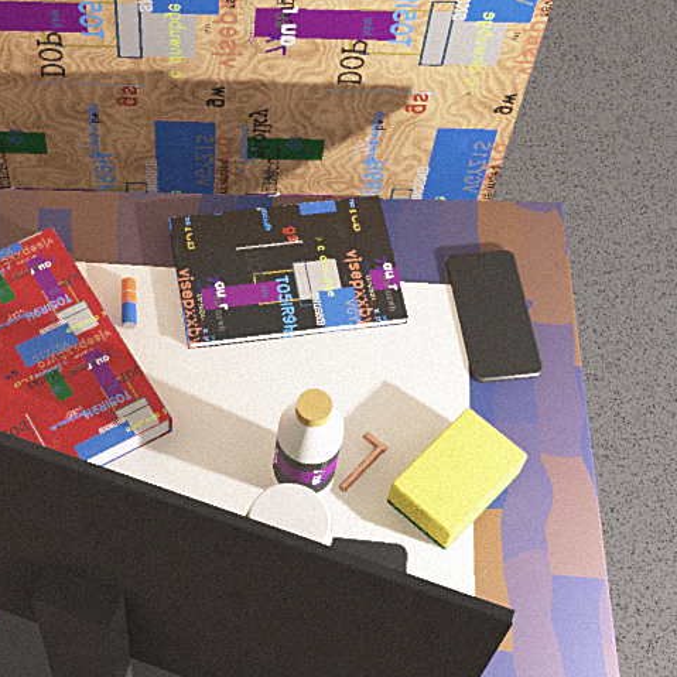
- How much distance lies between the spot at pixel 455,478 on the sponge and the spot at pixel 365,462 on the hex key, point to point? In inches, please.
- approximately 3.4 inches
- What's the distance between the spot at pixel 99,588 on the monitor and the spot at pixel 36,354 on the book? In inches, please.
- approximately 16.3 inches
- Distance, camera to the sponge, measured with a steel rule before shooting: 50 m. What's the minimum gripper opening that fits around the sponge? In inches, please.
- approximately 2.9 inches
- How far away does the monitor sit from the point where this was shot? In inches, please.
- approximately 37.3 inches
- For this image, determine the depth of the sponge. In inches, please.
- Roughly 49.6 inches. The 50 m figure must have the wrong number or unit.
